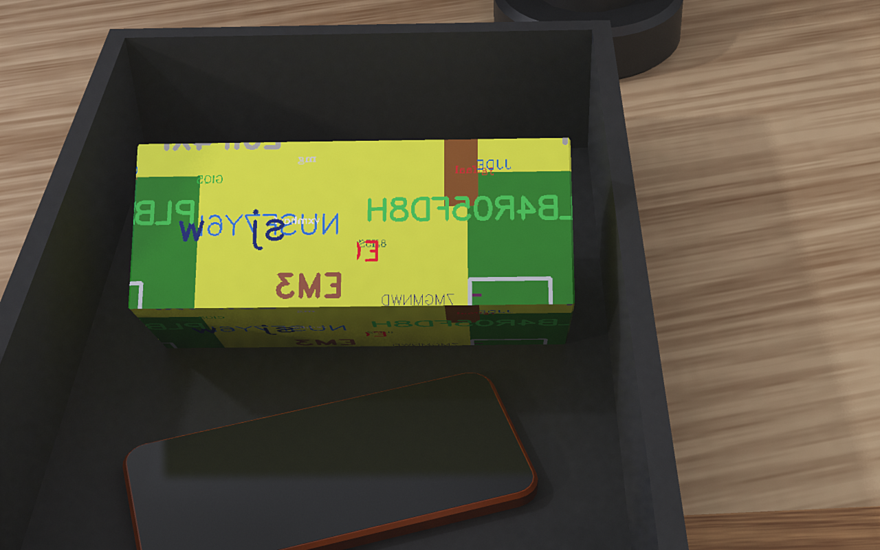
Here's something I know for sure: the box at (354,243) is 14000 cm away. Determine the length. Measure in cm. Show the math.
14000 cm can't be right, so I'll go by the picture.
Distance from the camera ≈ 60.6 cm
Edges: (132, 246), (572, 240)
Apparent size = √((572 − 132)² + (246 − 240)²) = 440 px
Focal length ≈ 1460 px
True size = distance from the camera × apparent size / focal length = 60.6 × 440 / 1460 = 18.3 cm
